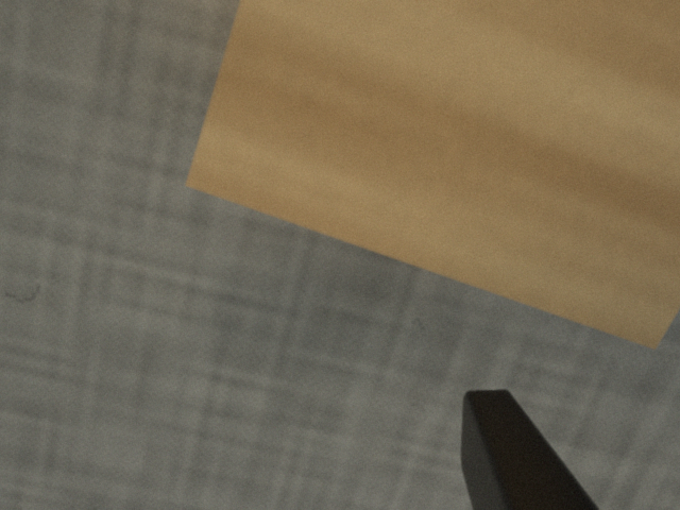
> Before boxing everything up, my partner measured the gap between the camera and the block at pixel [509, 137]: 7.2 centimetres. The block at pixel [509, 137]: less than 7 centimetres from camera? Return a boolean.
False
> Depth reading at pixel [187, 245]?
13.5 centimetres from the camera.
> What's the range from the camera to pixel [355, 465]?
The depth is 15.3 centimetres.
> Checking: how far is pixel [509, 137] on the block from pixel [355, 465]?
Straight line: 10 centimetres.
